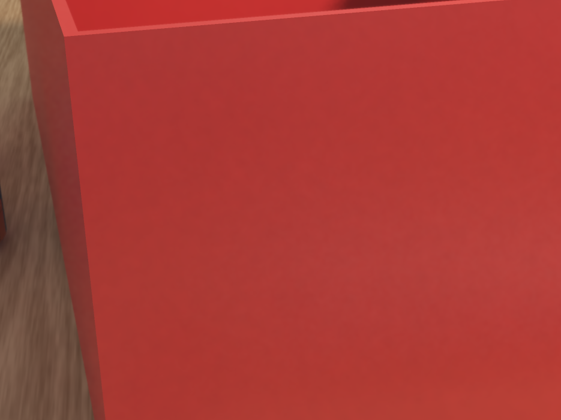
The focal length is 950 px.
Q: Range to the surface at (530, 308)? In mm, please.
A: about 405 mm
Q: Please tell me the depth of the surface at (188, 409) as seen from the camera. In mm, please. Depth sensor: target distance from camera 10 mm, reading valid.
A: It looks closer to 376 mm, so I'd double-check that 10 mm.
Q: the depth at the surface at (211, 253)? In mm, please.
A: about 349 mm
